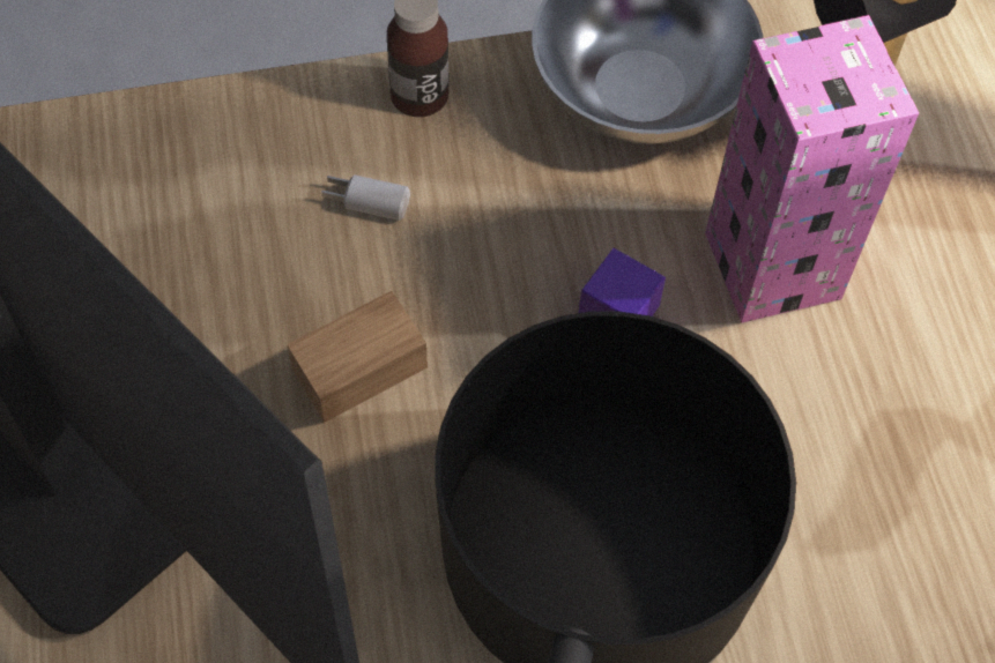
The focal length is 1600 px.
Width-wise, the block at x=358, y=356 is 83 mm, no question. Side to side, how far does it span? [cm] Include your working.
Physical size = 8.3 cm (given)
There's nothing to calculate: the width is 8.3 cm.
